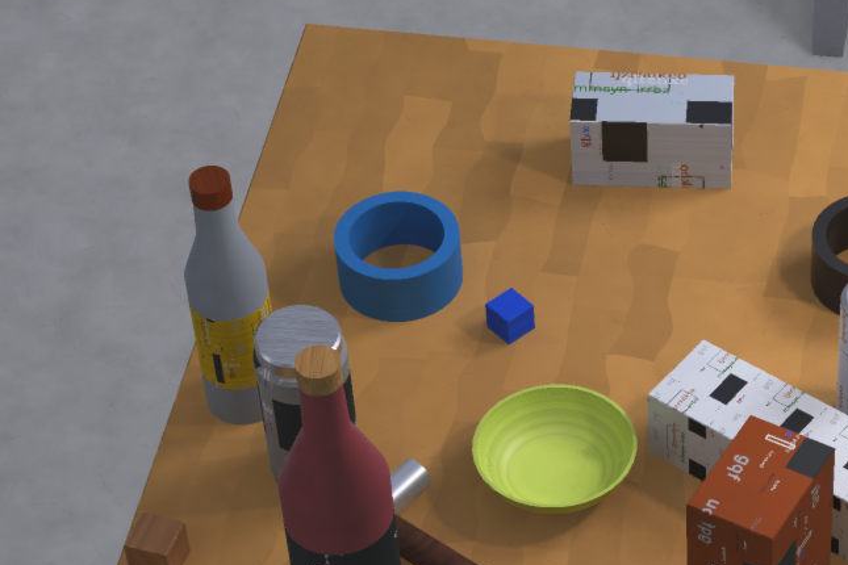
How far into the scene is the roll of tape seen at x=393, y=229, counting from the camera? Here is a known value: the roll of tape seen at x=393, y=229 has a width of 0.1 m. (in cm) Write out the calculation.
Physical span = 10.0 cm (from the question)
Opposite edges: (337, 262), (460, 251)
Span in the image = sqrt((460 - 337)**2 + (262 - 251)**2) = 123 px
Focal length ~ 3060 px
Distance from the camera = focal length * physical span / span in the image = 3060 * 10.0 / 123 = 248.8 cm
